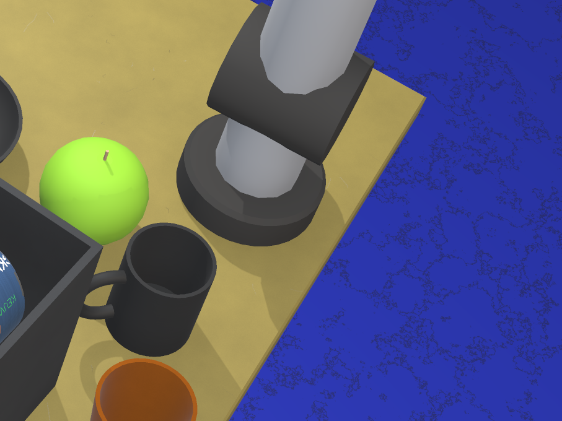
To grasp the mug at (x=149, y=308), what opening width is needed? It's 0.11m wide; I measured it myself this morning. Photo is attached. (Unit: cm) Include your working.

True size: about 11.0 cm (from the question)
There's nothing to calculate: the width is 11.0 cm.
